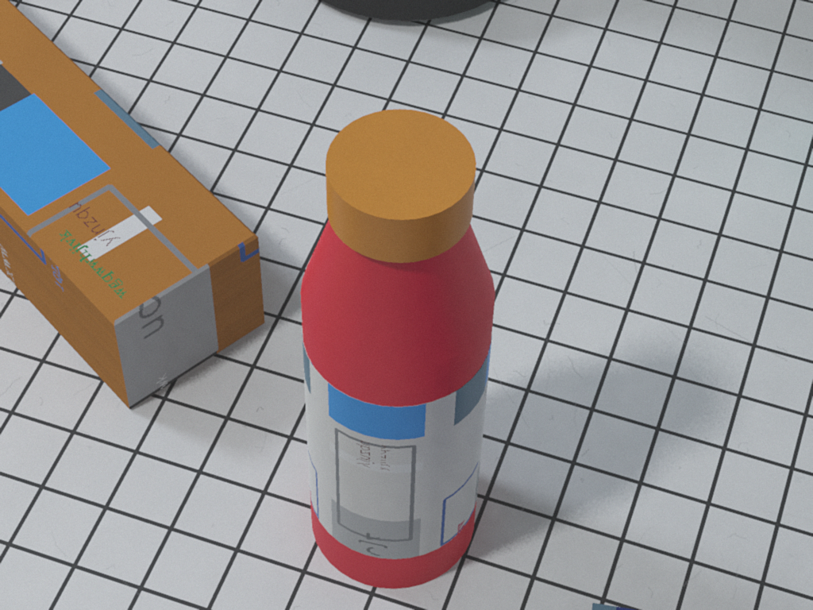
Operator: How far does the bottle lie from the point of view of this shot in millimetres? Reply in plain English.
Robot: I'd estimate 363 mm.
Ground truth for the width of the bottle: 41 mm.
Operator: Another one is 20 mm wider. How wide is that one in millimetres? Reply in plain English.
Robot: Going by the figure you gave, it's 61 mm.
